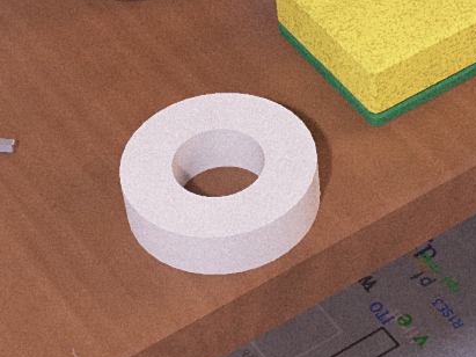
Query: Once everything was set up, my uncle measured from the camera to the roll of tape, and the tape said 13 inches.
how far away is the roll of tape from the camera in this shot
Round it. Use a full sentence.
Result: The camera depth at the roll of tape is 13 inches.
